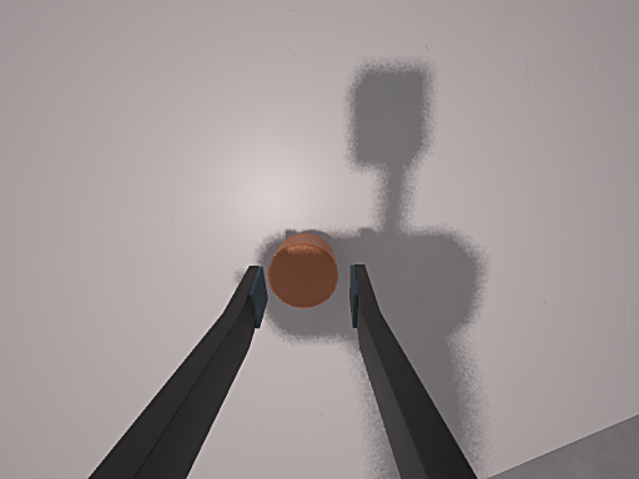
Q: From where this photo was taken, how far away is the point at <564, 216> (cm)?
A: 15.7
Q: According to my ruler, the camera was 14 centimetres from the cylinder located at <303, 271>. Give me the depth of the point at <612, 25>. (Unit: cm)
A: 13.3
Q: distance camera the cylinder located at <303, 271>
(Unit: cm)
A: 14
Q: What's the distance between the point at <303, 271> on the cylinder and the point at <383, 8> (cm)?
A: 13.2
